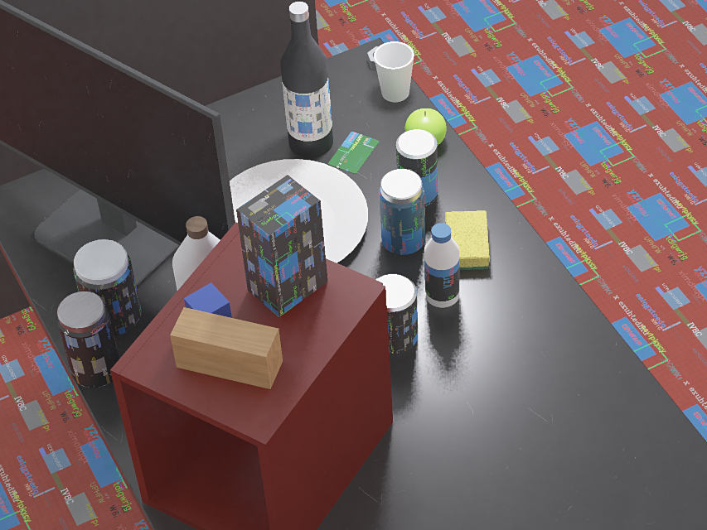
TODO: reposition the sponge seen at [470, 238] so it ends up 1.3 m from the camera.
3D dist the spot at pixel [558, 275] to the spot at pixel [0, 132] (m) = 0.94
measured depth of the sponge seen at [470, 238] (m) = 2.91
